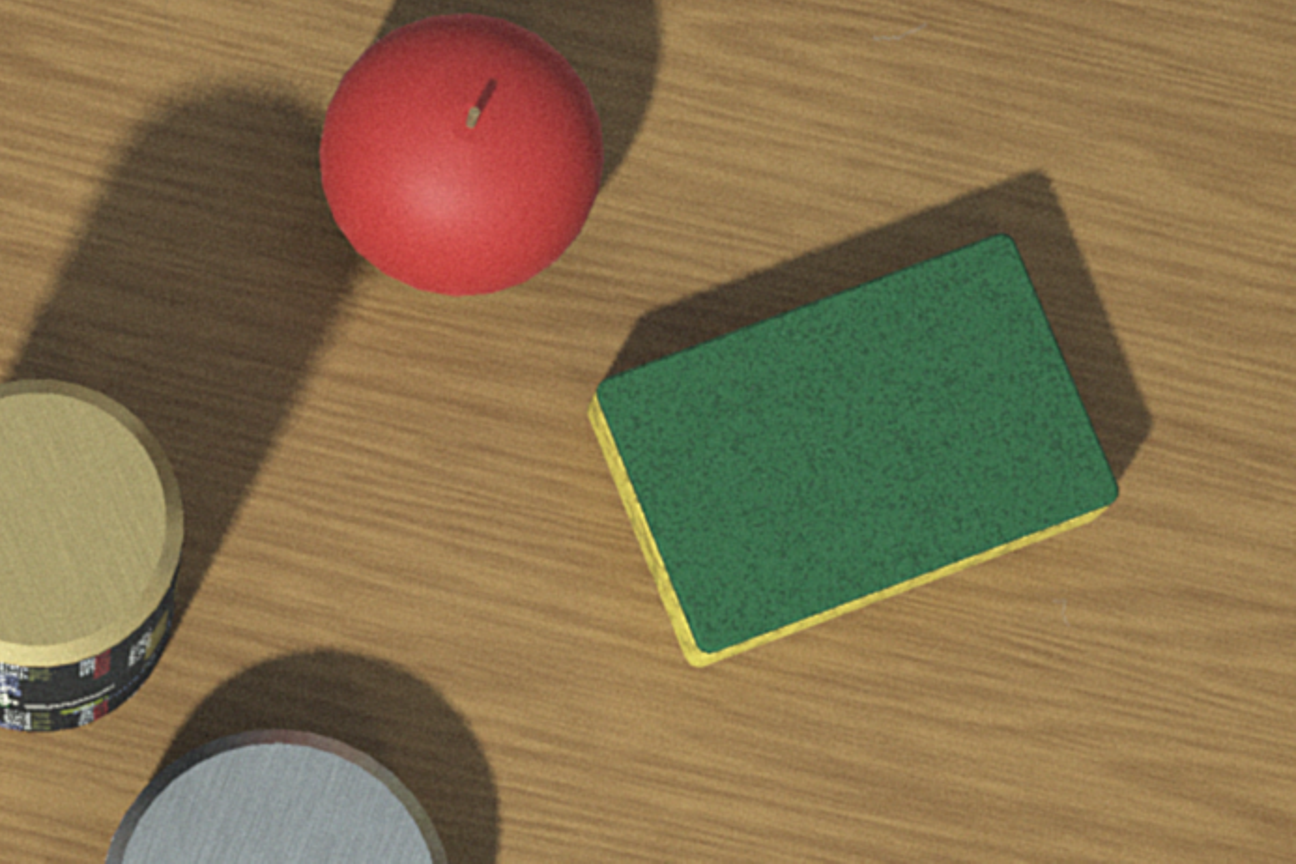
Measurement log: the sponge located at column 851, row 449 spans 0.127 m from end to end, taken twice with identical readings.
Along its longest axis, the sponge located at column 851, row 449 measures 0.127 m.
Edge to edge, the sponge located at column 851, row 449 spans 0.082 m.
